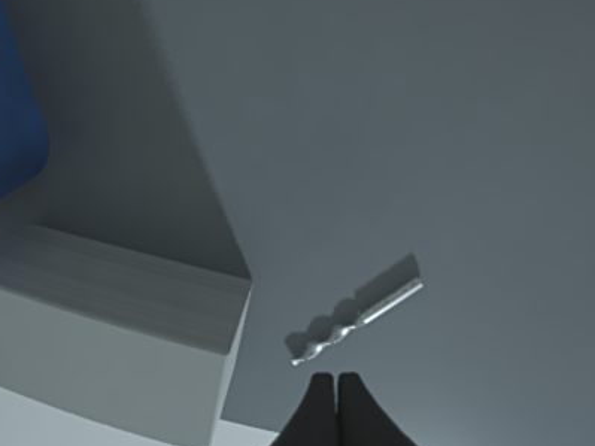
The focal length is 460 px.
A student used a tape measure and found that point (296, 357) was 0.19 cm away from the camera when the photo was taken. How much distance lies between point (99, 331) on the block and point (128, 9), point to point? 0.119 m.
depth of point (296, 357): It looks closer to 0.189 m, so I'd double-check that 0.19 cm.
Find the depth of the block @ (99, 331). 0.124 m.
